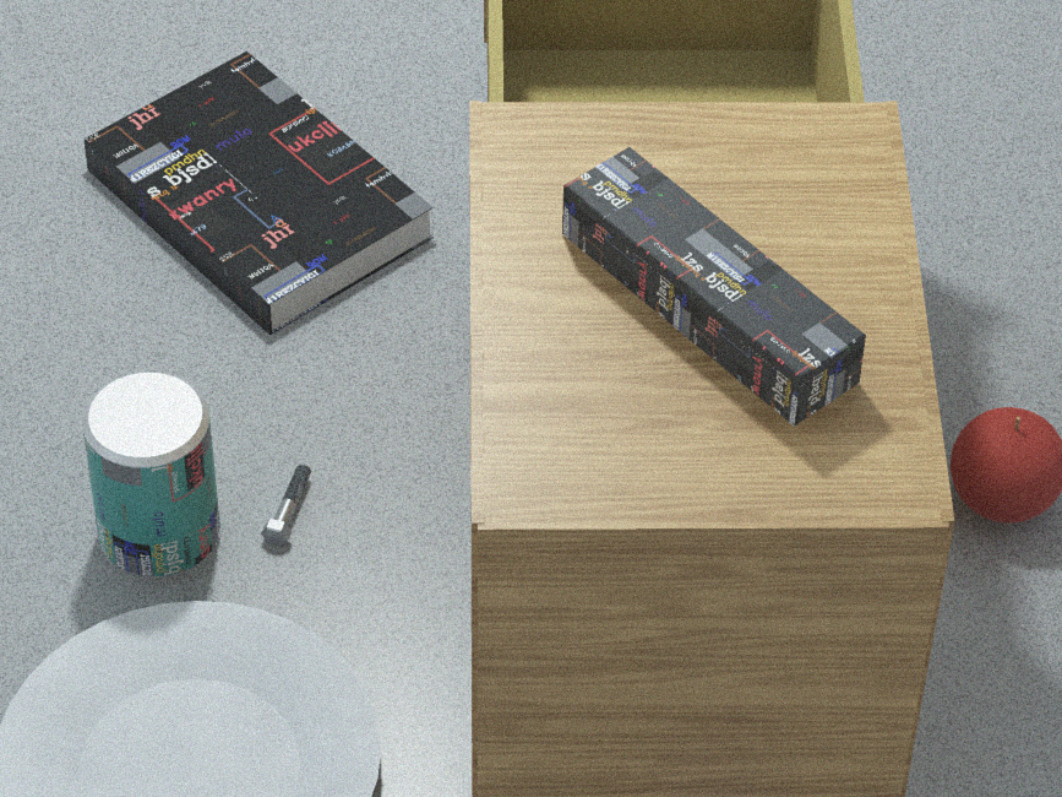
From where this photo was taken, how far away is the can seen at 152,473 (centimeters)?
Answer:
About 179 cm
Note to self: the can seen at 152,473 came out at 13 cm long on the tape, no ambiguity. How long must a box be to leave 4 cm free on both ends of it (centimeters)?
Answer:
21 cm
